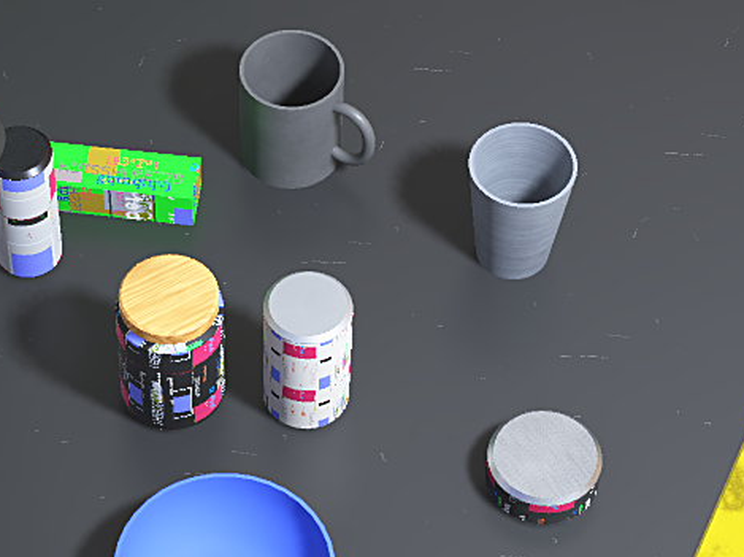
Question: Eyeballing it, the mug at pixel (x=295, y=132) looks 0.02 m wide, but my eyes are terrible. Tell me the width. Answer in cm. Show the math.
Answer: Depth ≈ 219.3 cm
Endpoints: (240, 129), (343, 87)
Size in the image = sqrt((343 - 240)^2 + (129 - 87)^2) = 111 px
Focal length ≈ 2760 px
True size = depth * size in the image / focal length = 219.3 * 111 / 2760 = 8.8 cm
